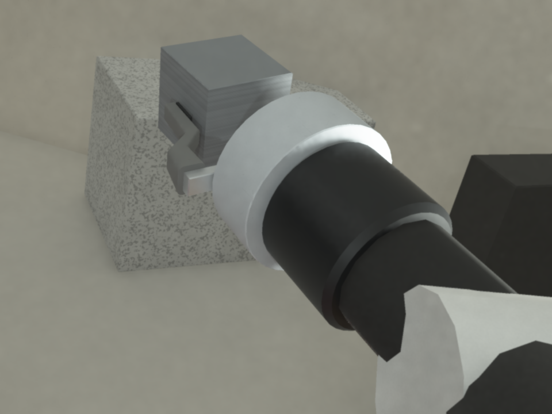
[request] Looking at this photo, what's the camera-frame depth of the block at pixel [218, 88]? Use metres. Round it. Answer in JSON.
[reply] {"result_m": 0.36}
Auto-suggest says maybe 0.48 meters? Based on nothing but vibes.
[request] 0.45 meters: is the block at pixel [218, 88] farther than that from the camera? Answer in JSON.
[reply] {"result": false}
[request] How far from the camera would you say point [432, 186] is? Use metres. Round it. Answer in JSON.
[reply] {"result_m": 2.8}
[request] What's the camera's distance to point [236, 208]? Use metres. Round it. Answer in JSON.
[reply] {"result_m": 0.32}
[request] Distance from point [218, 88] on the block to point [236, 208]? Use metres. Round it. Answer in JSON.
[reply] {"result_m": 0.07}
